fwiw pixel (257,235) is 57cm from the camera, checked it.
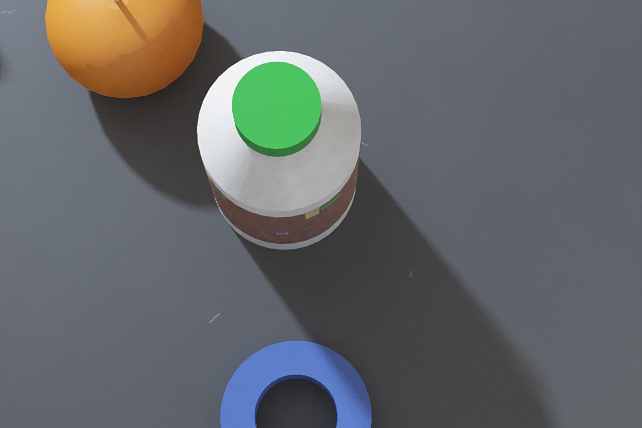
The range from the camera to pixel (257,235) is 57cm.
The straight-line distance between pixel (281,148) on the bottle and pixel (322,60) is 11.8cm.
